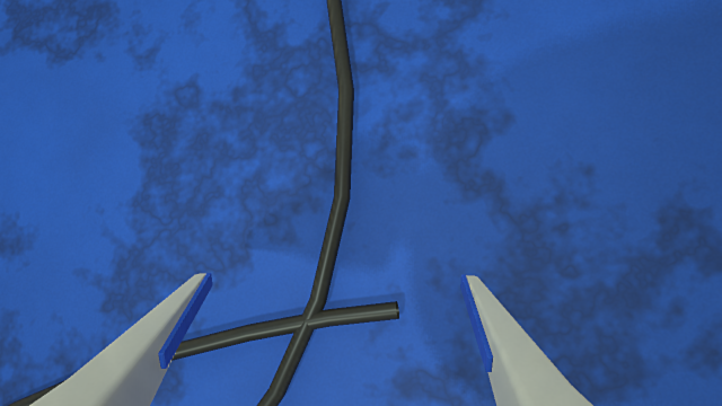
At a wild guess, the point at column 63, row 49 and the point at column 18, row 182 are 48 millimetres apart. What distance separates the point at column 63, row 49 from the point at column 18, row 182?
approx. 52 millimetres

